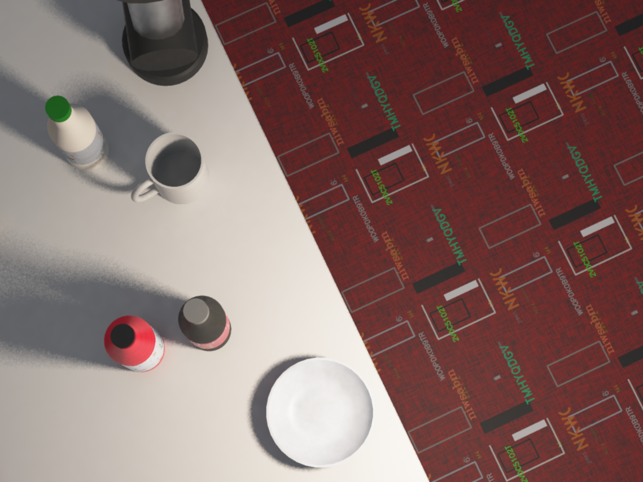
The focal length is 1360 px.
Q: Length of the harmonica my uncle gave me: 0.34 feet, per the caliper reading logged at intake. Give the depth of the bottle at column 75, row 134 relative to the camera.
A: 5.7 feet
